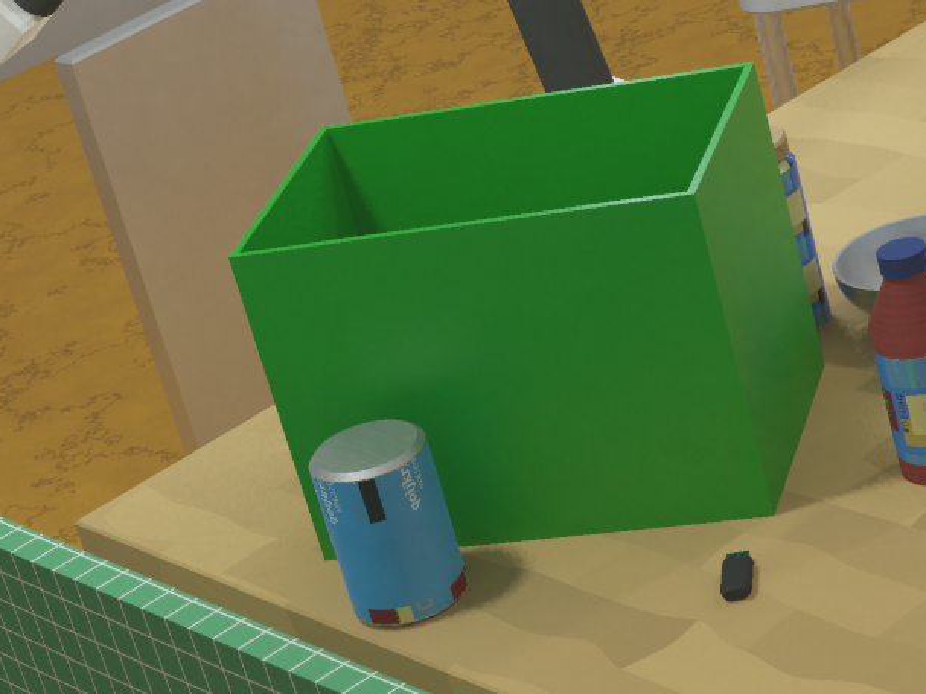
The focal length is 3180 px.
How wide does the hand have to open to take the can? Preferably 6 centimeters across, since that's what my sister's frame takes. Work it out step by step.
Depth ≈ 193.0 cm
Edge pixels: (332, 541), (446, 506)
Span in the image = √((446 − 332)² + (541 − 506)²) = 119 px
Physical span = depth × span in the image ÷ focal length = 193.0 × 119 ÷ 3180 = 7.2 cm
